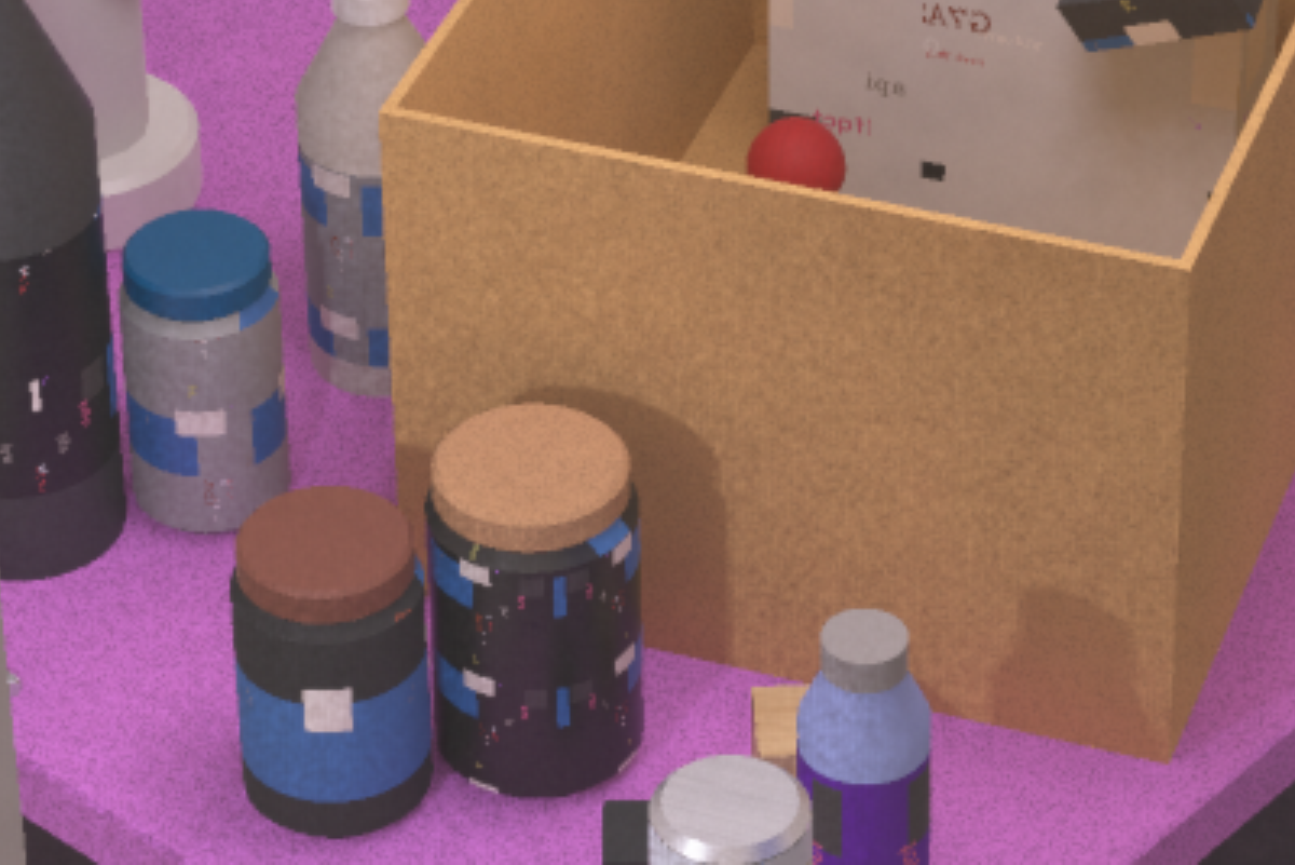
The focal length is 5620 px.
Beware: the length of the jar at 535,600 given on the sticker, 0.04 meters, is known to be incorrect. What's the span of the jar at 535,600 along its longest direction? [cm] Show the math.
Depth ≈ 201.2 cm
Edges: (530, 406), (538, 797)
Size in the image = √((538 − 530)² + (797 − 406)²) = 391 px
Real size = depth × size in the image ÷ focal length = 201.2 × 391 ÷ 5620 = 14.0 cm
